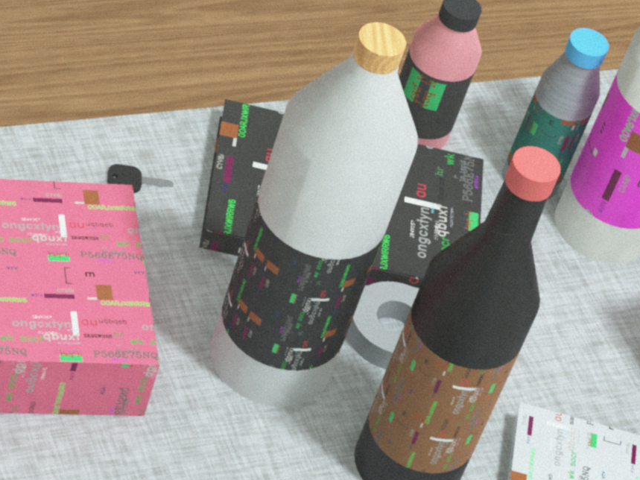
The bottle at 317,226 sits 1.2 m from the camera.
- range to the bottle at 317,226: 1.2 m
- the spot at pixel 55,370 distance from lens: 1.23 m
